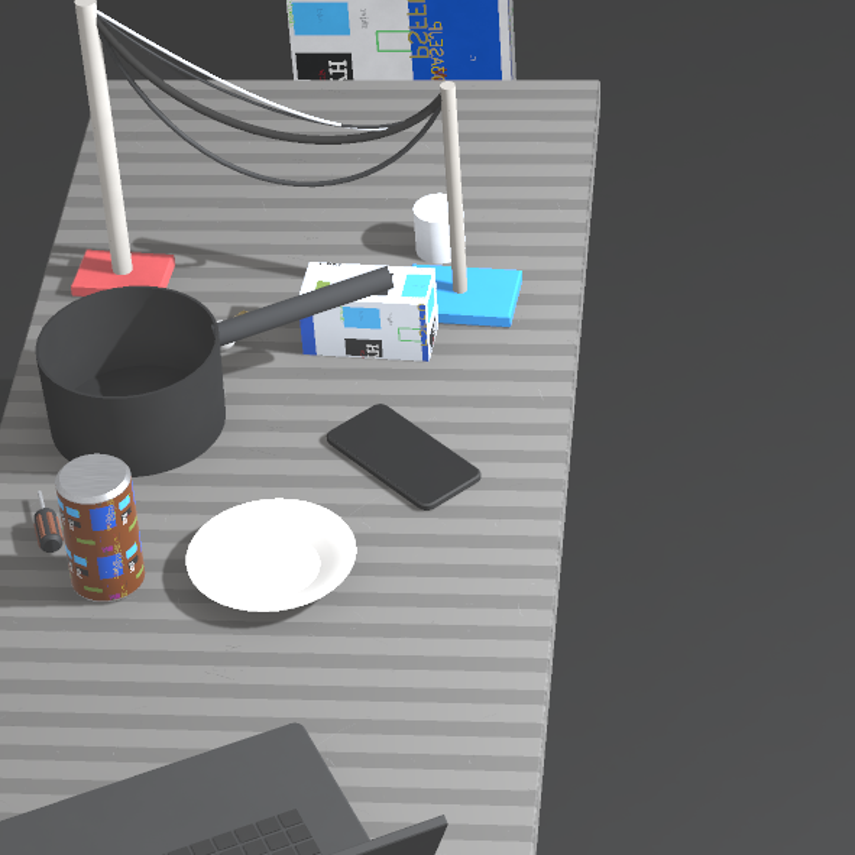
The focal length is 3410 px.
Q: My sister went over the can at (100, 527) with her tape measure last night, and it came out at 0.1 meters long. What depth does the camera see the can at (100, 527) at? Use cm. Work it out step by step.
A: Actual span ≈ 10.0 cm (as stated)
Opposite edges: (89, 454), (112, 601)
Span in the image = √((112 - 89)² + (601 - 454)²) = 149 px
Depth = focal length × actual span / span in the image = 3410 × 10.0 / 149 = 228.9 cm
